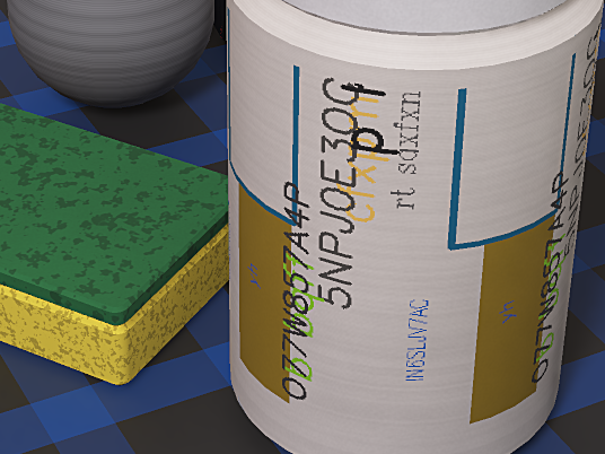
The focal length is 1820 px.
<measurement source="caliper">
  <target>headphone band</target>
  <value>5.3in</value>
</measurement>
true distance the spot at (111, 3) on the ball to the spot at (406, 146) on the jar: 7in
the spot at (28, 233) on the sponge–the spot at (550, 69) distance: 7in
